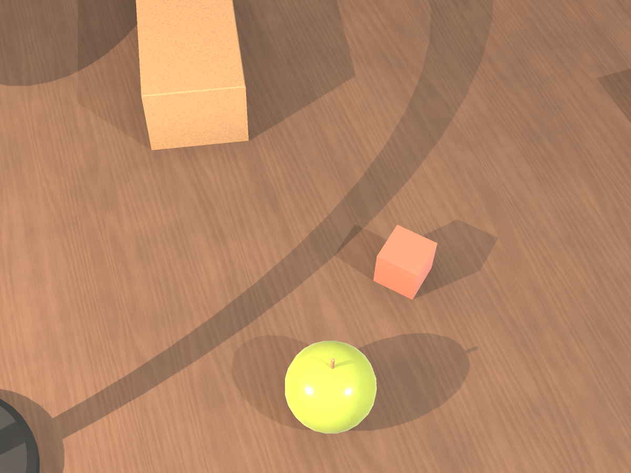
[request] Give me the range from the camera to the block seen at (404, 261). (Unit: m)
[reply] 0.634 meters.
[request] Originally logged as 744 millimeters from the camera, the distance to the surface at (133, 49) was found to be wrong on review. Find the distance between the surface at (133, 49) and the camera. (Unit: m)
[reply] 0.798 meters.
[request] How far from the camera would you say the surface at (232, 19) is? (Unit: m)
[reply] 0.73 meters.
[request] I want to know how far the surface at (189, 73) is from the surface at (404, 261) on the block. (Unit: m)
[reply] 0.225 meters.
